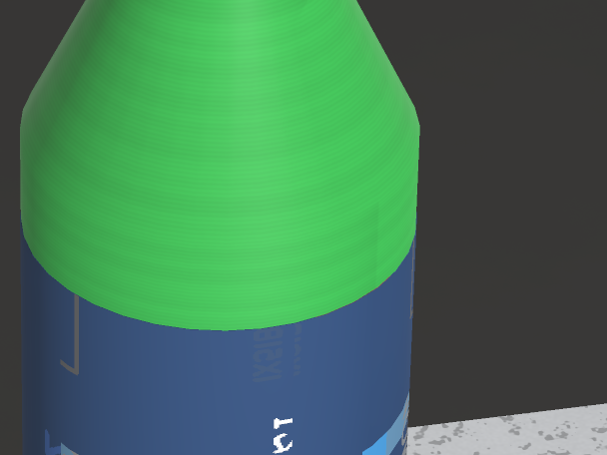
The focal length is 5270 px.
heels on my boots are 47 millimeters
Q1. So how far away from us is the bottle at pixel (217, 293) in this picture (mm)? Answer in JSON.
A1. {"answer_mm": 678}

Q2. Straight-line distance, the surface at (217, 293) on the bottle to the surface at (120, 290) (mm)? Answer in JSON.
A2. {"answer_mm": 13}

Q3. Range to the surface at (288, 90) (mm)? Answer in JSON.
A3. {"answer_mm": 672}

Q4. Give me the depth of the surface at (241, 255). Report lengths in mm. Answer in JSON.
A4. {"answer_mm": 675}

